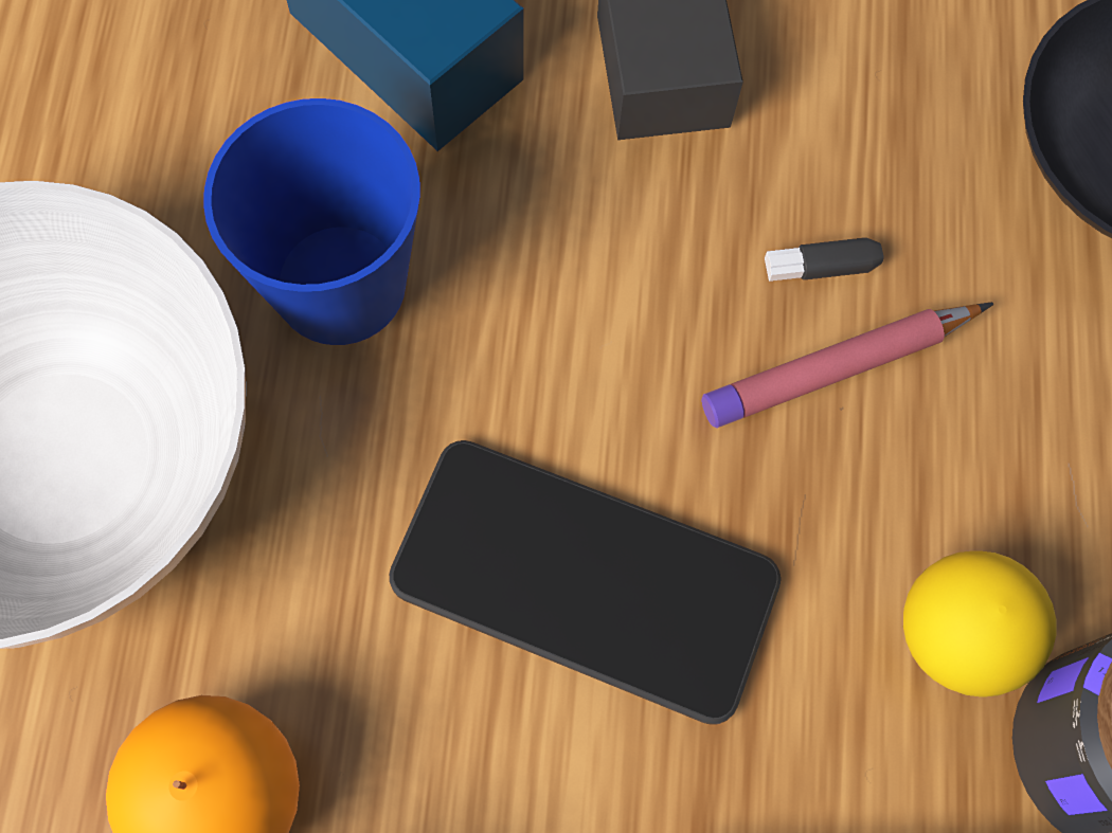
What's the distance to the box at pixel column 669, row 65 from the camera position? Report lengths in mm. 603 mm, roughly.
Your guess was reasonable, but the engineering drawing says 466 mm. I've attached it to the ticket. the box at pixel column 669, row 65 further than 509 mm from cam No.
